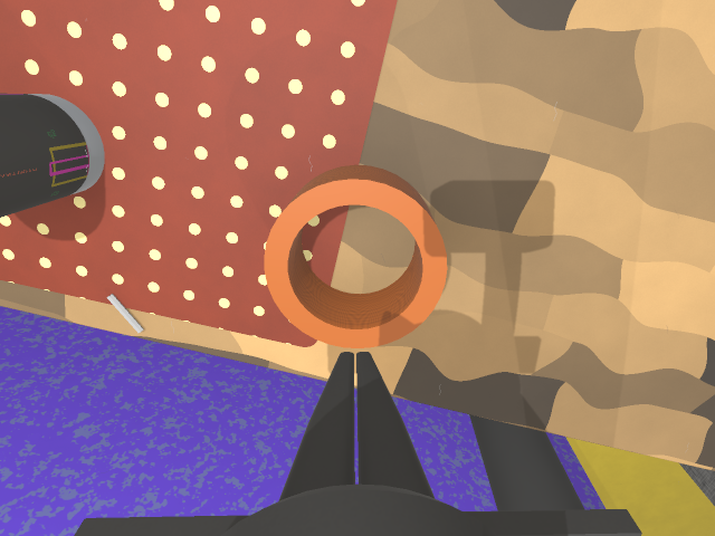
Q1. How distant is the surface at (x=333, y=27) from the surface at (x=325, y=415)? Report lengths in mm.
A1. 206 mm

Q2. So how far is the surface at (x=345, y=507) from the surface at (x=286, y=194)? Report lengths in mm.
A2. 220 mm

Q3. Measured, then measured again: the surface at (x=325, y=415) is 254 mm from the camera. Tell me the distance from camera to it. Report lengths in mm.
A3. 254 mm

